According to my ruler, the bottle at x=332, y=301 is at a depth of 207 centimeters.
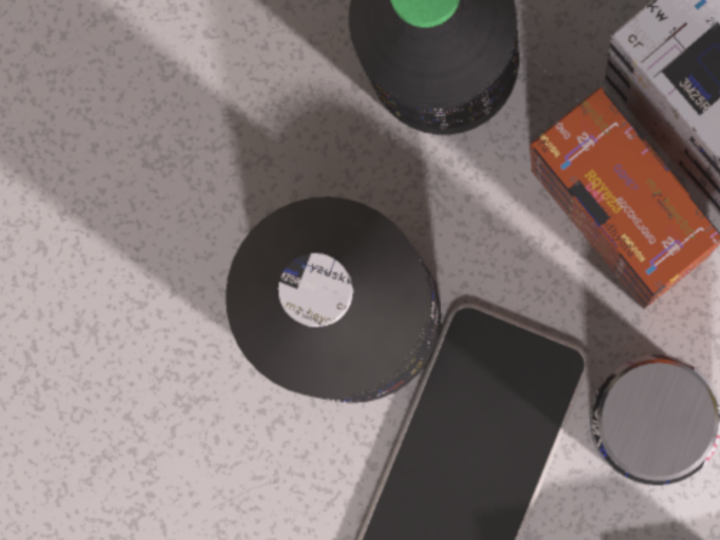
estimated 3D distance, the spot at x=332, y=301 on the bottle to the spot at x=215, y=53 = 46 centimeters
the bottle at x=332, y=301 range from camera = 207 centimeters
